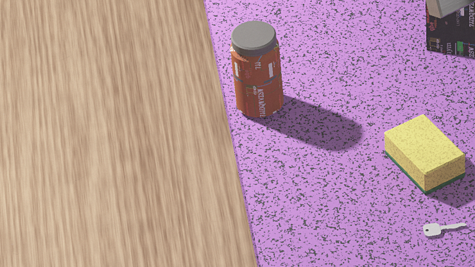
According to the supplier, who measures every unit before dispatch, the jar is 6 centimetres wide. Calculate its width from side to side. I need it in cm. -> 6
